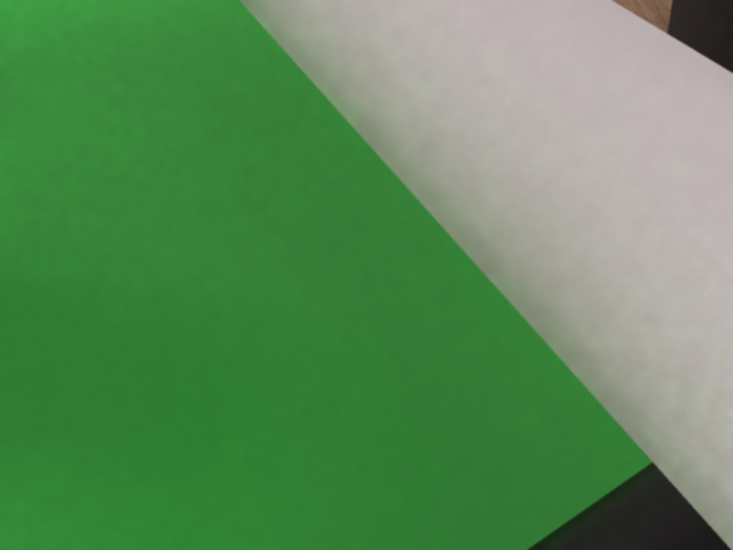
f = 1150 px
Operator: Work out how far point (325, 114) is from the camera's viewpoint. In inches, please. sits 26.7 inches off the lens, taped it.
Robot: 26.7 inches
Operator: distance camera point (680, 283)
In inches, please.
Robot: 6.6 inches
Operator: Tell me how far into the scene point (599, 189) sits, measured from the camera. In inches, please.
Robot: 7.3 inches
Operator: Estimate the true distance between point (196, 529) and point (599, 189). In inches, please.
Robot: 11.6 inches
